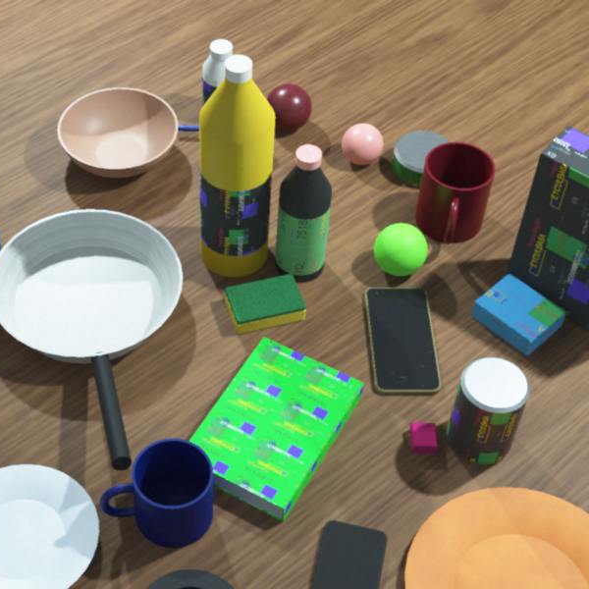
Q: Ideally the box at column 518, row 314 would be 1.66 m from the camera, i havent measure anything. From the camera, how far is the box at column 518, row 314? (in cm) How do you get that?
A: Actual size ~ 9.1 cm
Edge pixels: (487, 291), (548, 335)
Apparent size = sqrt((548 - 487)**2 + (335 - 291)**2) = 75 px
Focal length ~ 1200 px
Distance = focal length * actual size / apparent size = 1200 * 9.1 / 75 = 145.6 cm
